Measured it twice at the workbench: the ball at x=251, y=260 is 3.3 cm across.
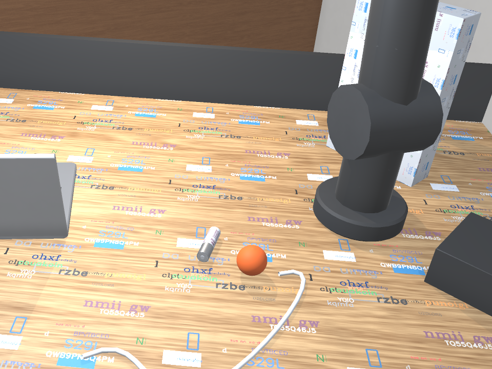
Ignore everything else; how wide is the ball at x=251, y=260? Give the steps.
Physical size: about 3.3 cm (as stated)
Answer: 3.3 cm
